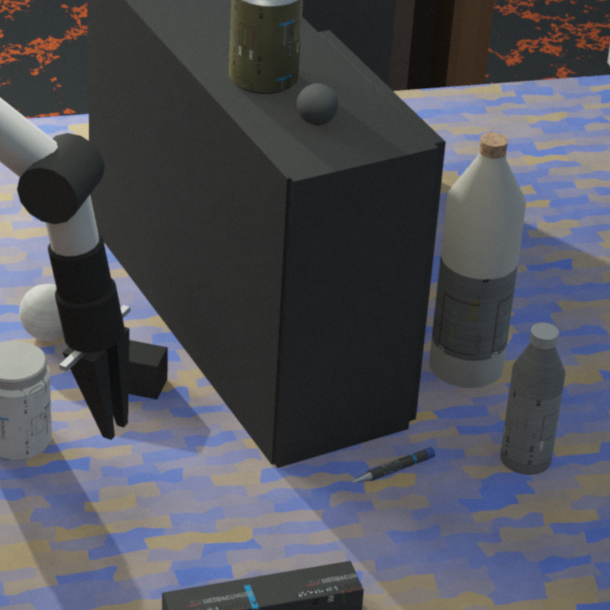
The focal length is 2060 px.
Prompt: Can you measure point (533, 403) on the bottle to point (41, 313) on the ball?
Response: 0.58 m.

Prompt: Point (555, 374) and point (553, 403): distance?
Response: 0.04 m.

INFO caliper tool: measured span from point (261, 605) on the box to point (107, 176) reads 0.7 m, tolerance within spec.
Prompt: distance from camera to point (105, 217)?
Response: 2.58 m.

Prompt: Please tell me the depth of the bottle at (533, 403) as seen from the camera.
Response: 2.22 m.

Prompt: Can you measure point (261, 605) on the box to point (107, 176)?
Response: 0.7 m.

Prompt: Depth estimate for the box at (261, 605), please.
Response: 2.04 m.

